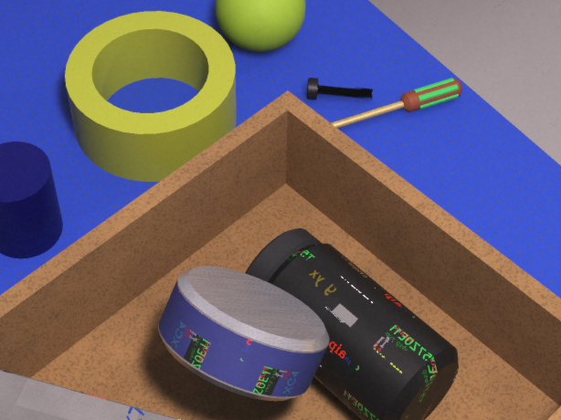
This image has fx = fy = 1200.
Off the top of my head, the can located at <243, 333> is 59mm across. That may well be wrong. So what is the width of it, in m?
0.082m.
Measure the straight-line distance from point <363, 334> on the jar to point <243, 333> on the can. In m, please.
0.086m.
